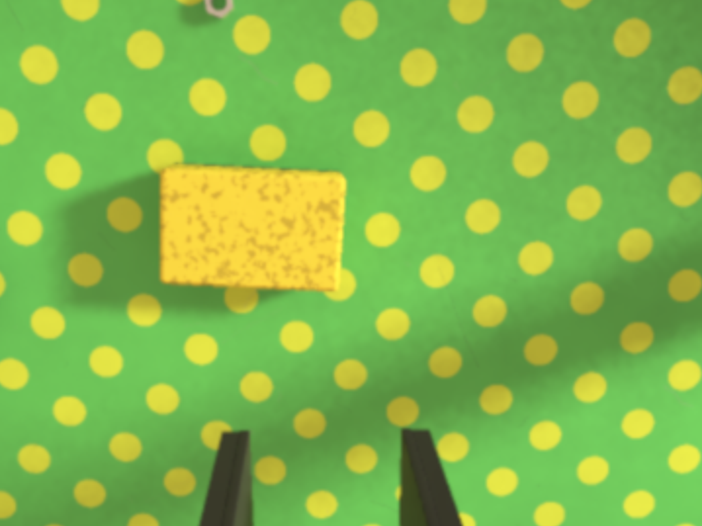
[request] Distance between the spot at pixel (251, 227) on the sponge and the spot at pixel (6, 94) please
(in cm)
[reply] Estimated: 14.5 centimeters.
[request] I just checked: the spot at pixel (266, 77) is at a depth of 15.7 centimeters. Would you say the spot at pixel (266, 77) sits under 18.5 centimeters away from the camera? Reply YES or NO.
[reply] YES
